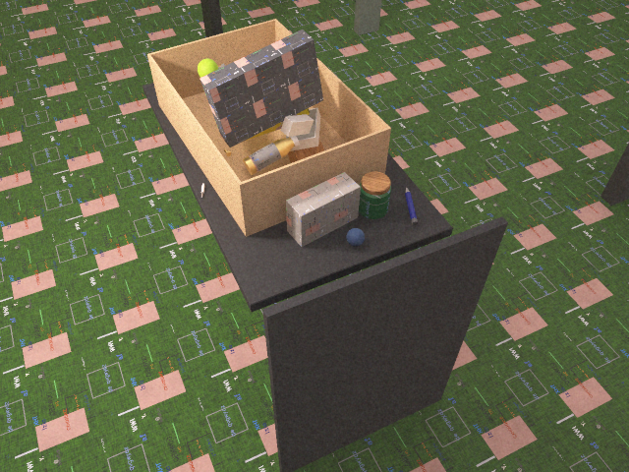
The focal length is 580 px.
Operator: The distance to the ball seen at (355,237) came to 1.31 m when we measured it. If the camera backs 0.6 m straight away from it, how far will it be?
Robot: 1.91 m
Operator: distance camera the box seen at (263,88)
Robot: around 1.33 m
